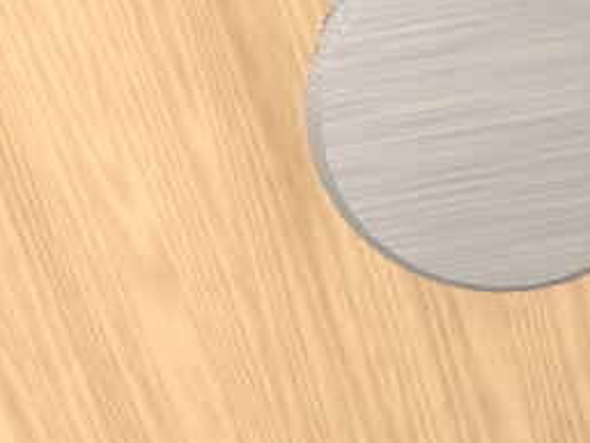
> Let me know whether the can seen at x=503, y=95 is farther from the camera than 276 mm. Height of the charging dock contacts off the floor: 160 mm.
No.
